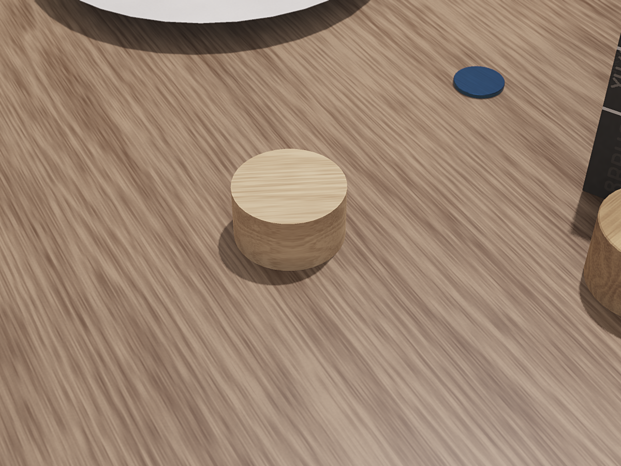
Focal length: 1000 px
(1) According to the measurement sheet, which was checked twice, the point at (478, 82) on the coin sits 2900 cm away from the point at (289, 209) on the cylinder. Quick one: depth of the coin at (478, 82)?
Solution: 41.1 cm.
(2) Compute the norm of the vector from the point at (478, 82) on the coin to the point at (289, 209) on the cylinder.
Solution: That 2900 cm doesn't fit this picture. I'd estimate 12.7 cm.
